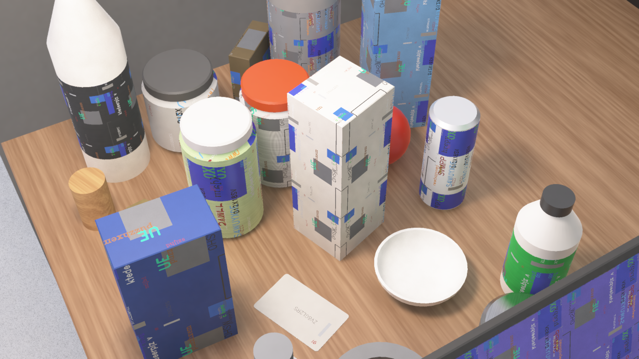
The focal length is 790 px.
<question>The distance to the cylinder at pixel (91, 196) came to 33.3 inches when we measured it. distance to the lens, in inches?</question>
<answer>The camera is 33.3 inches from the cylinder at pixel (91, 196).</answer>
